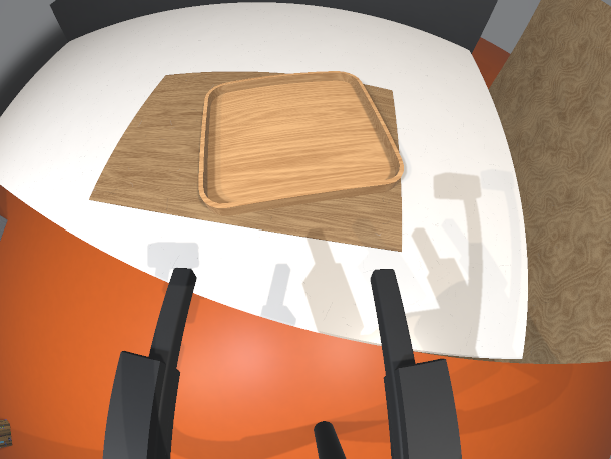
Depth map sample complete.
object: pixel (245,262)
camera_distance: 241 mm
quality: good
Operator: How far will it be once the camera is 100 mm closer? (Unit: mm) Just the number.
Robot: 141
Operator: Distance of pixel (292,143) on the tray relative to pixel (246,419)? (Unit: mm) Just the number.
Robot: 1103
